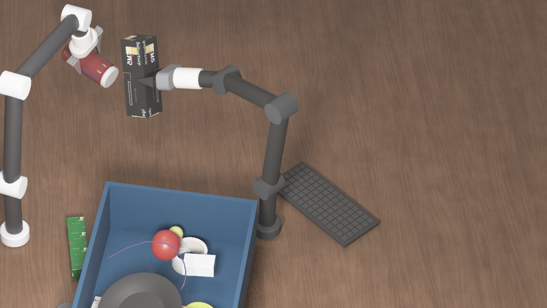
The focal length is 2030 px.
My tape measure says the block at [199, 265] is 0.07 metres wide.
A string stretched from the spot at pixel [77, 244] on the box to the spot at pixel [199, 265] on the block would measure 0.31 metres.
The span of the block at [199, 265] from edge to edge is 0.07 metres.
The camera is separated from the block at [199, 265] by 4.73 metres.
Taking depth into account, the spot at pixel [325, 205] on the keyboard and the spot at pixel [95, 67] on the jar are 0.67 metres apart.
